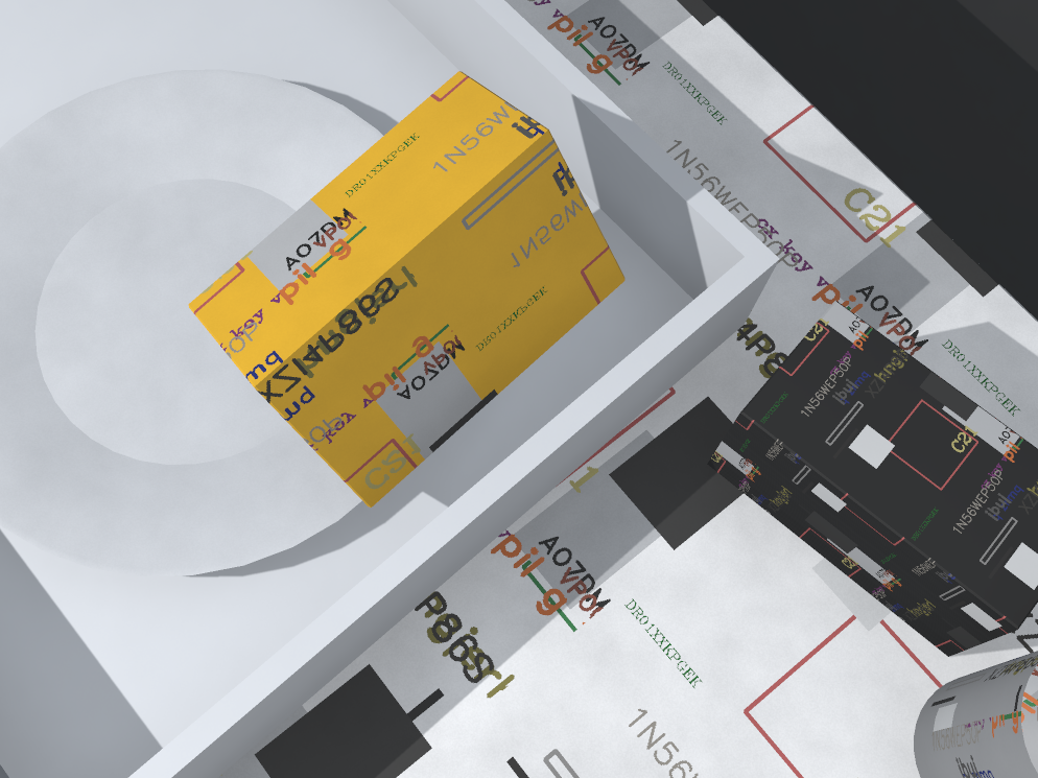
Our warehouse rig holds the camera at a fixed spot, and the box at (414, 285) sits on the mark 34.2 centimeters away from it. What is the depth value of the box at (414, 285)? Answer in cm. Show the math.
Depth ~ 34.2 cm (from the question)
Answer: 34.2 cm
